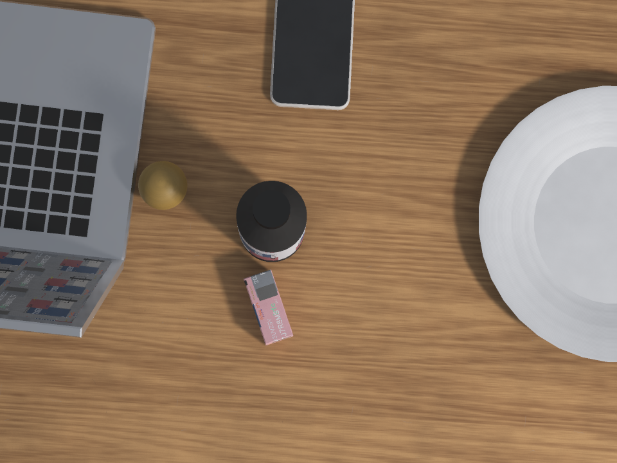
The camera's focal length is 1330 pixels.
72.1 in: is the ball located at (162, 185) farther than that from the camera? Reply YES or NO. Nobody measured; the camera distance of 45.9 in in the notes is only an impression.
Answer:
NO
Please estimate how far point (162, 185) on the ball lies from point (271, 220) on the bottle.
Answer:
5.5 in
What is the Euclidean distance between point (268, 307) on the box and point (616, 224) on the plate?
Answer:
12.7 in
